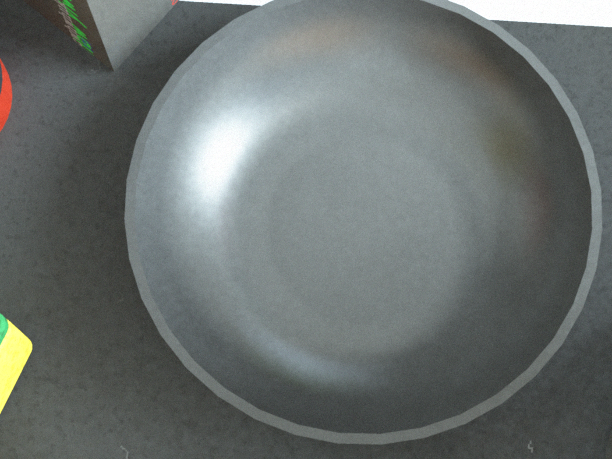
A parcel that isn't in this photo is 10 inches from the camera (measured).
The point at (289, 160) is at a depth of 17.7 inches.
